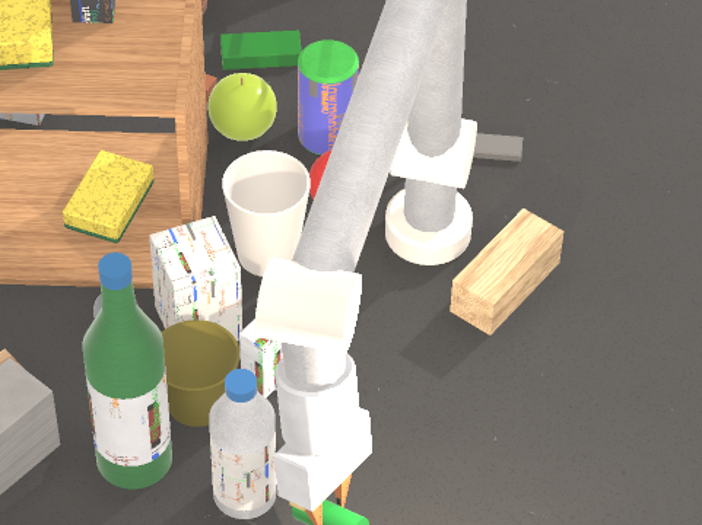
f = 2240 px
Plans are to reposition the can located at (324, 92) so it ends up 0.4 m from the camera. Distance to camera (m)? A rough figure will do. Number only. 2.4
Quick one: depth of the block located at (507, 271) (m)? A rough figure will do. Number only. 2.3
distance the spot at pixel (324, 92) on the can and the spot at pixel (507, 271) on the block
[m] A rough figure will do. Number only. 0.3
